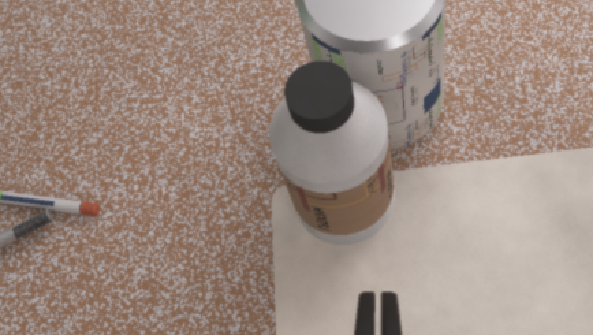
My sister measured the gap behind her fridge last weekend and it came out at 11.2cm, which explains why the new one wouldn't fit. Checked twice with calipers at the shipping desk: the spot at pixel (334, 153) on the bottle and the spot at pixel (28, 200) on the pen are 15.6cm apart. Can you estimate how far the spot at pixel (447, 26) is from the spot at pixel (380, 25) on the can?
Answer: ~10.4cm
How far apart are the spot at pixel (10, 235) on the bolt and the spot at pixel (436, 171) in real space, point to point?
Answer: ~18.1cm
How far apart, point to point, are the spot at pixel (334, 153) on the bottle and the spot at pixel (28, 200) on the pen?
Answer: 15.6cm
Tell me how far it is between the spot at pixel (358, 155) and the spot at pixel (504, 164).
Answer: ~9.2cm
